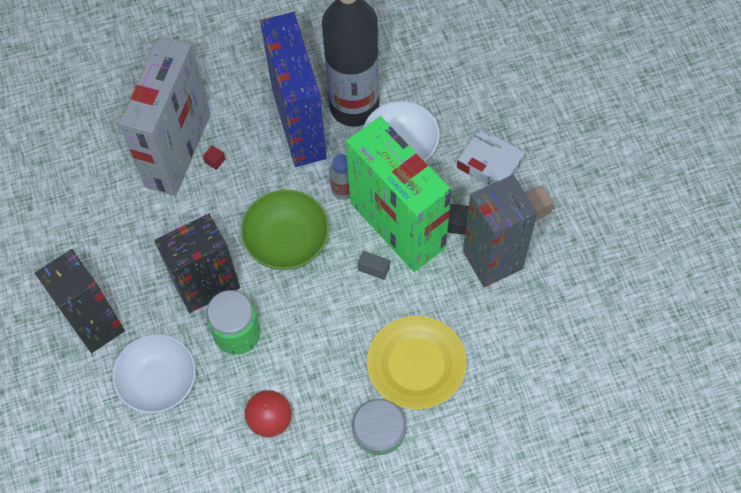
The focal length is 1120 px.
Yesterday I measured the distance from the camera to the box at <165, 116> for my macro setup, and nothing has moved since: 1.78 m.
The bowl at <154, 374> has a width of 0.13 m.
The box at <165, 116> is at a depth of 1.78 m.
